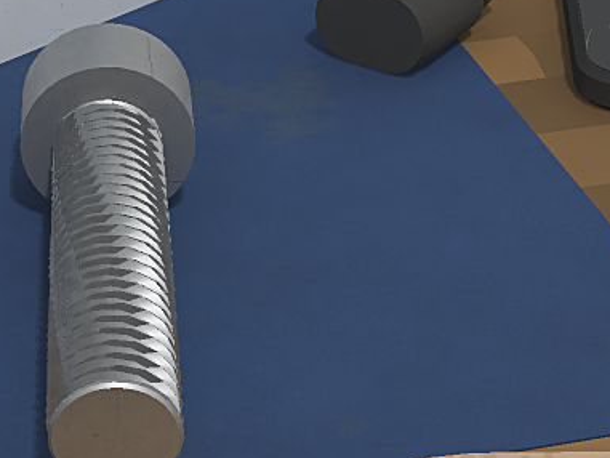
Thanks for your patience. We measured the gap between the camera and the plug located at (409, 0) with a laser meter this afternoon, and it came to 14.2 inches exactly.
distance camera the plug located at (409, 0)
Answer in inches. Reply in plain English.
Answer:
The depth of the plug located at (409, 0) is 14.2 inches.
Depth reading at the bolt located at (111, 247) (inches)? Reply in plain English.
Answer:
The bolt located at (111, 247) is at a depth of 10.9 inches.
